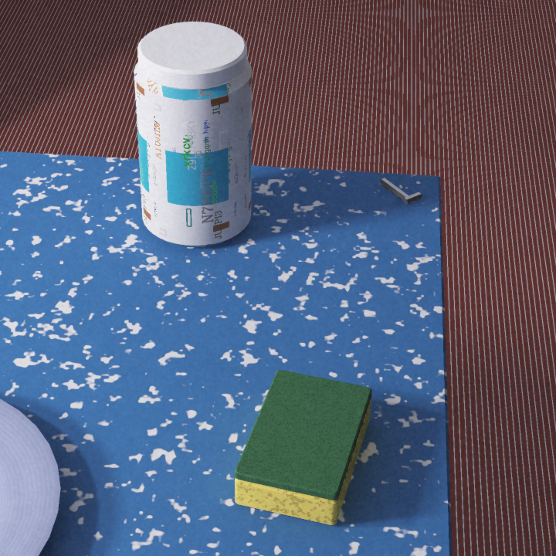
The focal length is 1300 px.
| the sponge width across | 6.4 cm. |
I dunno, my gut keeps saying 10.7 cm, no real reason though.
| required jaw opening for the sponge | 6.4 cm. |
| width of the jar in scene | 8.2 cm. |
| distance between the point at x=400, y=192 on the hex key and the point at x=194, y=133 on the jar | 20 cm. |
